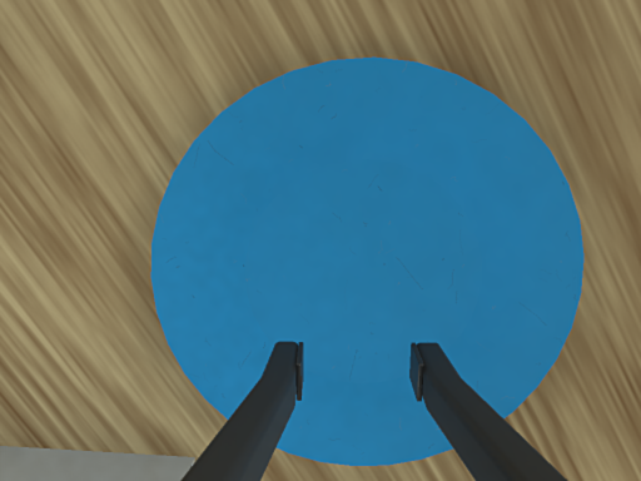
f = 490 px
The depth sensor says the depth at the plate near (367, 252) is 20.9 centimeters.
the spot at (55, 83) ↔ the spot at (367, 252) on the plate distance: 14.5 centimeters.
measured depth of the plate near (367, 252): 20.9 centimeters.
